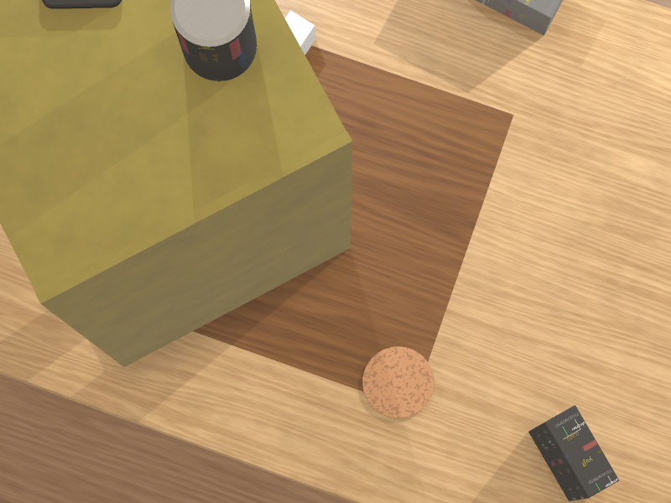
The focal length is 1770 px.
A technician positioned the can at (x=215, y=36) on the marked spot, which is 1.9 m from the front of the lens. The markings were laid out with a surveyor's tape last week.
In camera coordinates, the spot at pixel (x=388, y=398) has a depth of 2.77 m.
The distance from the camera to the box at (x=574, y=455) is 2.53 m.
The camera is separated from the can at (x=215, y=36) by 1.9 m.
